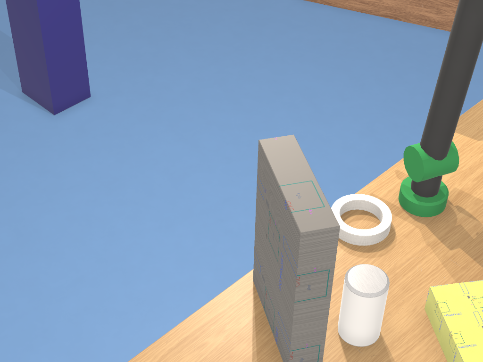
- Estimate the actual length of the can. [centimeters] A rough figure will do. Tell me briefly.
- 13cm end to end.
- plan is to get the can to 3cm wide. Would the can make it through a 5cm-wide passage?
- No.
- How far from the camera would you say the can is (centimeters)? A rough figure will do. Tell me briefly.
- 126cm, roughly.
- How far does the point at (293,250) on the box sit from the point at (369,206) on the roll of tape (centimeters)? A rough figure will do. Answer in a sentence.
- It's about 45cm.
